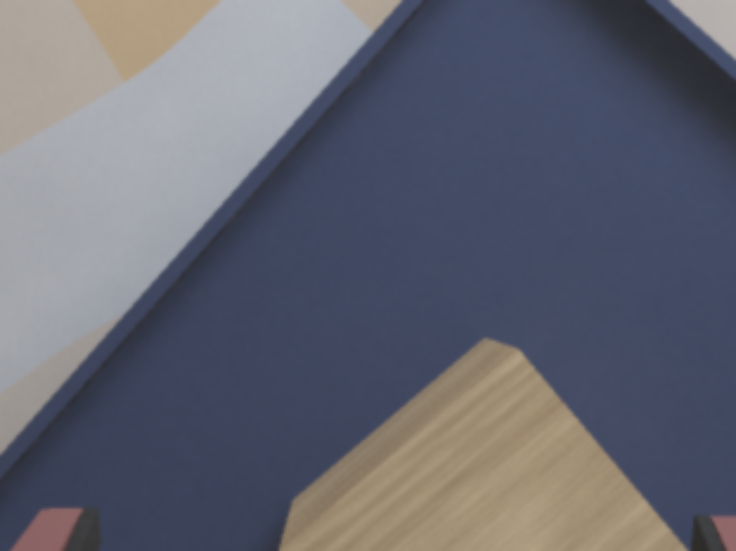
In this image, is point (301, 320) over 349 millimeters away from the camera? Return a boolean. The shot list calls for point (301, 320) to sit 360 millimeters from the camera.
False.
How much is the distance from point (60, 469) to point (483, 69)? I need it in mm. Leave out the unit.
121
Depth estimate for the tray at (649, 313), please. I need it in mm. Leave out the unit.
260
